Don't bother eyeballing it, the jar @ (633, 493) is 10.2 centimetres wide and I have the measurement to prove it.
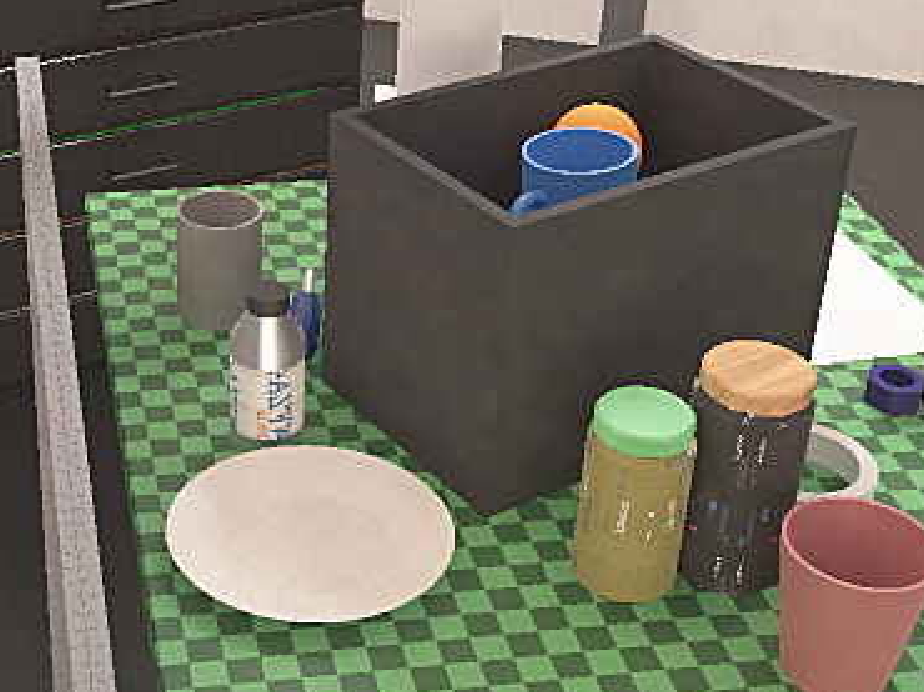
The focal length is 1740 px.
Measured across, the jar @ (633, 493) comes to 10.2 centimetres.
